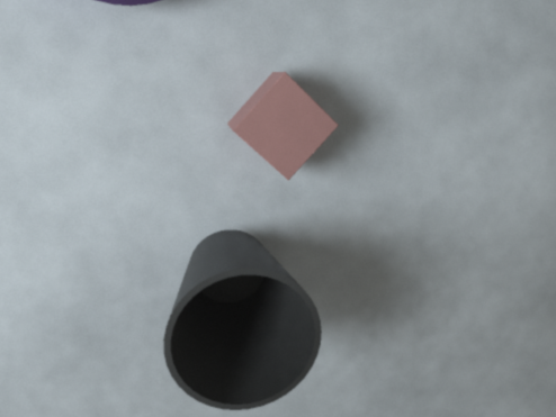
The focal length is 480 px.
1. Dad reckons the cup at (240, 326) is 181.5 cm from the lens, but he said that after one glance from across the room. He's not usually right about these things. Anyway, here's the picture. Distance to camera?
About 27.9 cm
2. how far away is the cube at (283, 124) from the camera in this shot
About 24.4 cm
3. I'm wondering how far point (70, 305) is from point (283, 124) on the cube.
About 16.6 cm
